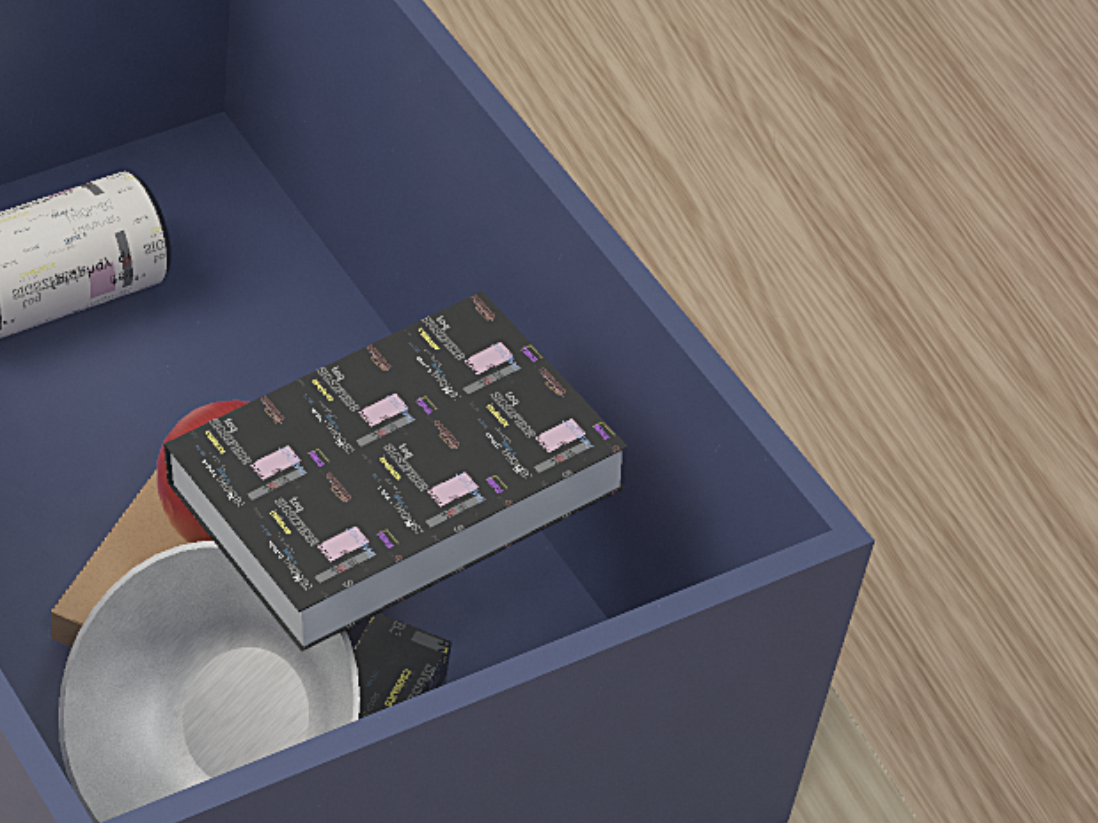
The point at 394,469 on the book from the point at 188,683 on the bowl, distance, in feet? 0.5 ft.
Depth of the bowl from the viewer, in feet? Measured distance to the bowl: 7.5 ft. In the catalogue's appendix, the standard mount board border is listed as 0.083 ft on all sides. 7.5 ft.
